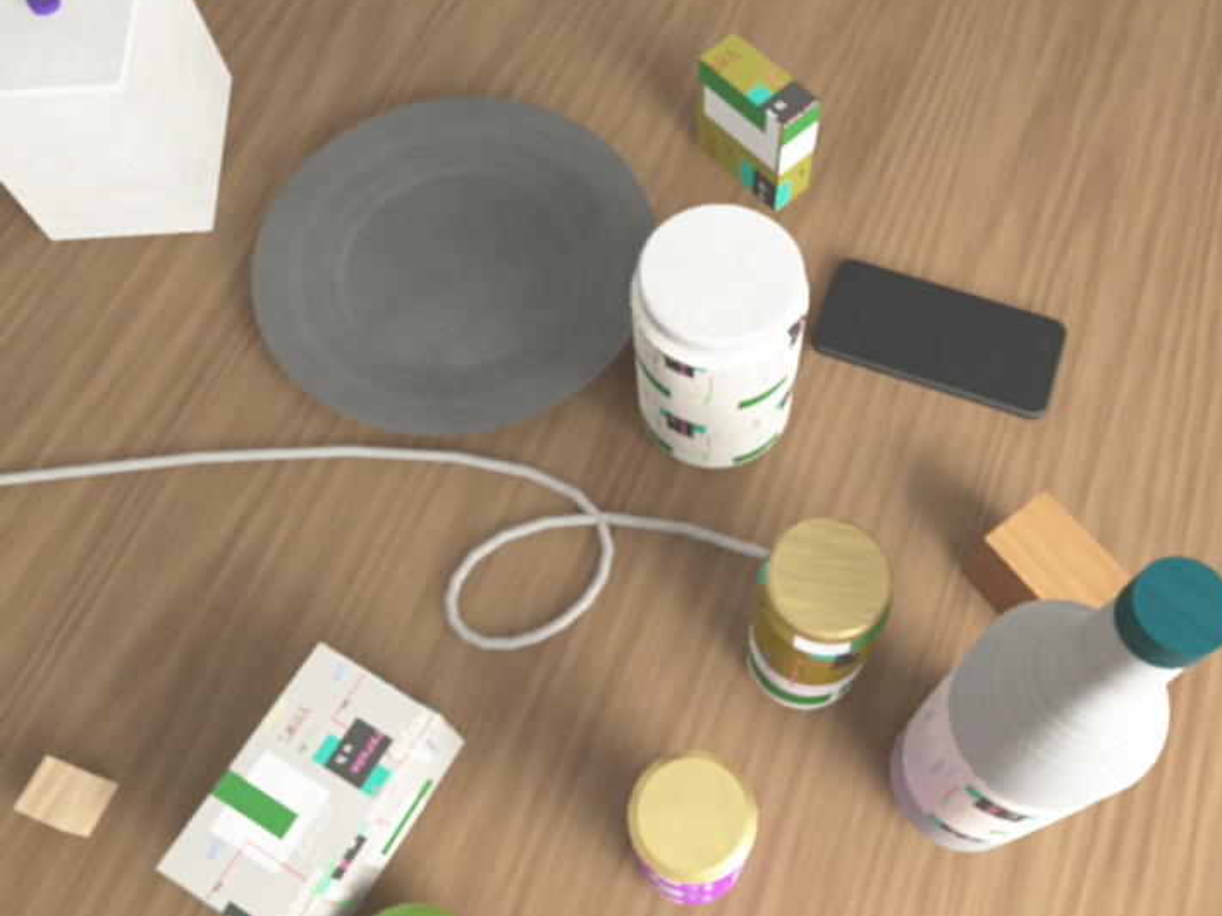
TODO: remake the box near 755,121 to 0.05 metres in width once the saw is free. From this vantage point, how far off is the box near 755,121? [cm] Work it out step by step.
Physical size ~ 9.0 cm
Opposite edges: (699, 73), (809, 166)
Size in pixels = sqrt((809 - 699)**2 + (166 - 73)**2) = 144 px
Focal length ~ 1150 px
Depth = focal length * physical size / size in pixels = 1150 * 9.0 / 144 = 71.9 cm
